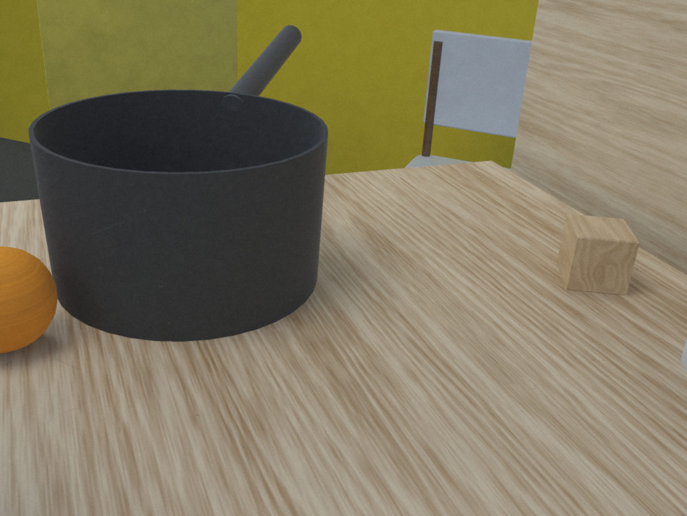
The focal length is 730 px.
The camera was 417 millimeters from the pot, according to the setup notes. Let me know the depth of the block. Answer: Relative to the camera, the block sits at a depth of 529 millimeters.
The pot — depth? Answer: The distance between the lens and the pot is 417 millimeters.
